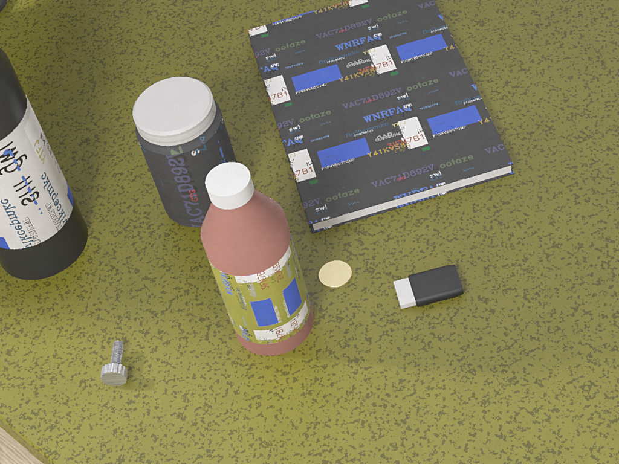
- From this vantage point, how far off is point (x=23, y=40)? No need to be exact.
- 125cm
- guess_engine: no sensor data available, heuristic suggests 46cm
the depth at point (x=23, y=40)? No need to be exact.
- 125cm
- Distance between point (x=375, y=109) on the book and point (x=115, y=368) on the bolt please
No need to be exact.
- 31cm
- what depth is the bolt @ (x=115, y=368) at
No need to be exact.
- 96cm
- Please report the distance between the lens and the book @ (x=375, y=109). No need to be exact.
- 109cm
